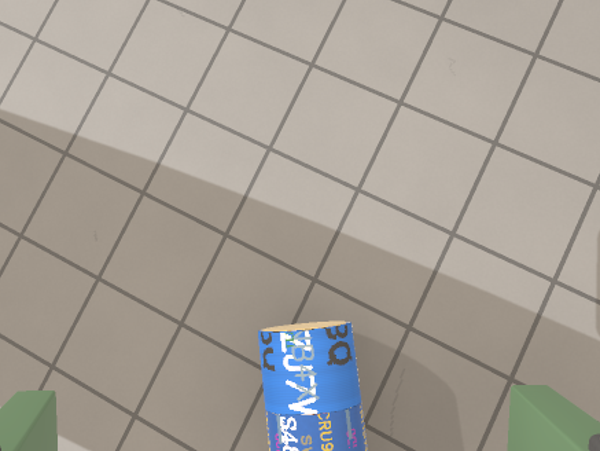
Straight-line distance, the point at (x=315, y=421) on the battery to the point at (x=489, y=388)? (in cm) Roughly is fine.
6
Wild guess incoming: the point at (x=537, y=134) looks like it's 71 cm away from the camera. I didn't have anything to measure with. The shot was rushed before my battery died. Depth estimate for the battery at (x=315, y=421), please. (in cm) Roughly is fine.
15
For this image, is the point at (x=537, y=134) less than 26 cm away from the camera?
Yes
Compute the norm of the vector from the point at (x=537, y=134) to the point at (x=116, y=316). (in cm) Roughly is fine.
14
